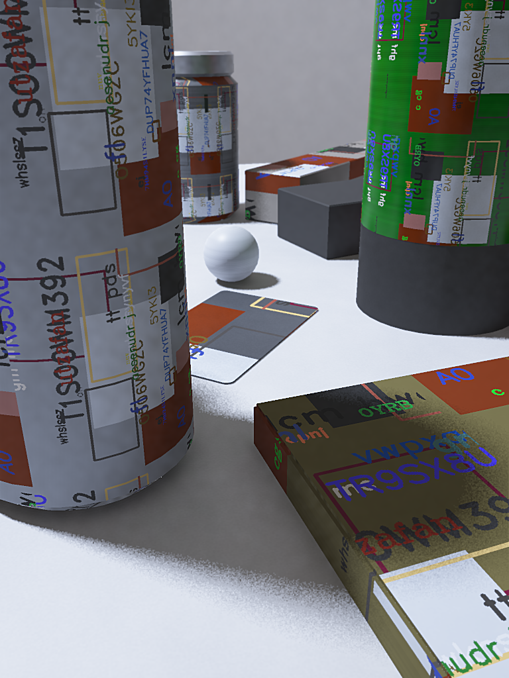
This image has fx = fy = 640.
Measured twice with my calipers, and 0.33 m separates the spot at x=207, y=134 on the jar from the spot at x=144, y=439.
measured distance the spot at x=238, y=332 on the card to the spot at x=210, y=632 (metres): 0.168
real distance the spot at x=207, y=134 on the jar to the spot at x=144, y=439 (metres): 0.33
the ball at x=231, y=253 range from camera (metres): 0.348
